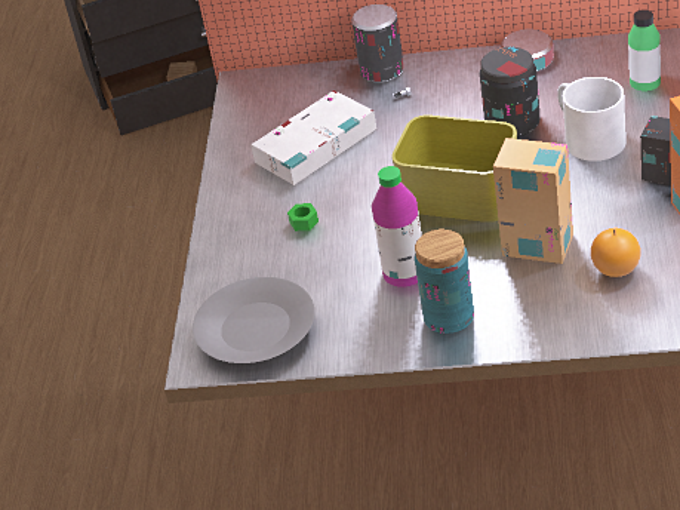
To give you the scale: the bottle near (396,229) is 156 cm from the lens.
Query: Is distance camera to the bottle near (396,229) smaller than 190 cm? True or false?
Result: true
